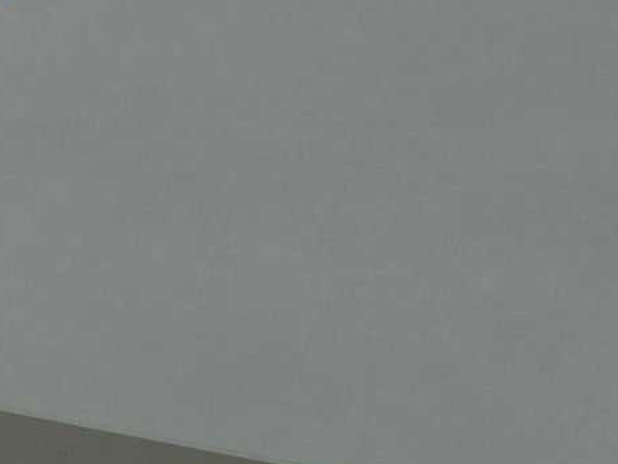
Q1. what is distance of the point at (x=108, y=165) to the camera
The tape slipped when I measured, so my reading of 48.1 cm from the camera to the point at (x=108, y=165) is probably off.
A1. 39.2 cm

